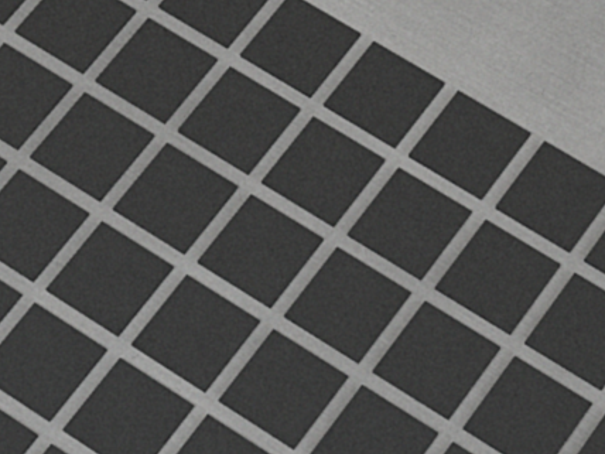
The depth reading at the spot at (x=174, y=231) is 0.375 meters.
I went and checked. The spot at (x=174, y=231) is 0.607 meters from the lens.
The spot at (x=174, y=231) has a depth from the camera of 0.607 meters.
